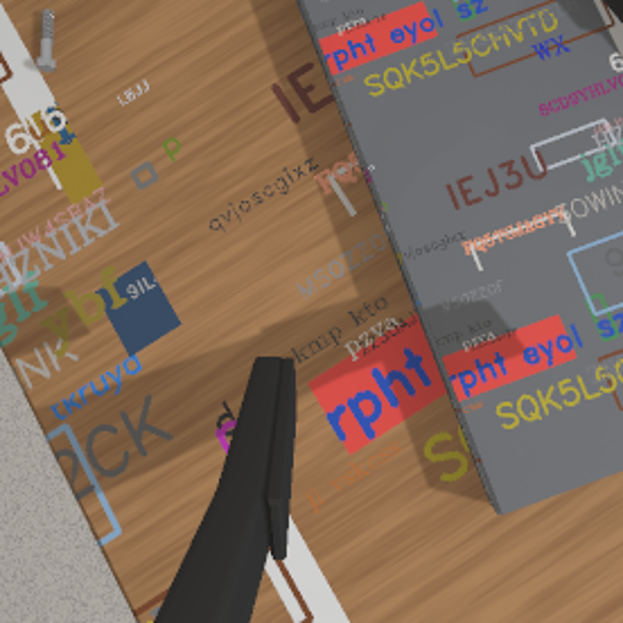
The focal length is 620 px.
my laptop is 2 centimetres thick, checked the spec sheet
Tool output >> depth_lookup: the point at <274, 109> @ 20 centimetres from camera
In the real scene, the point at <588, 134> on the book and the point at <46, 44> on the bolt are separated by 17.9 centimetres, point to point.
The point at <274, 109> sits 20 centimetres from the camera.
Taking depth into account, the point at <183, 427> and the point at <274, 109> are 10.5 centimetres apart.
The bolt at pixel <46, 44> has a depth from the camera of 20.7 centimetres.
